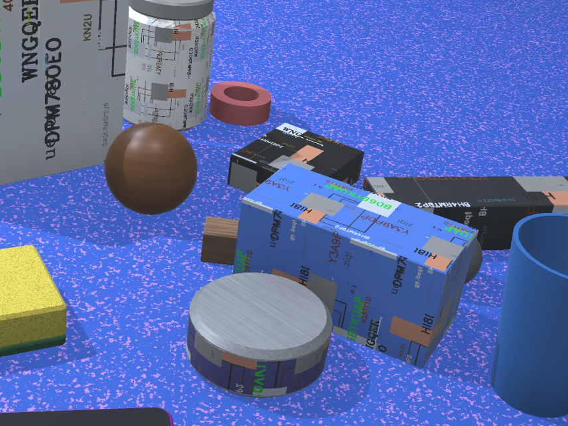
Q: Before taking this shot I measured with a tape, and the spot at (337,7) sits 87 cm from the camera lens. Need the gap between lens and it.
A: 87 cm.
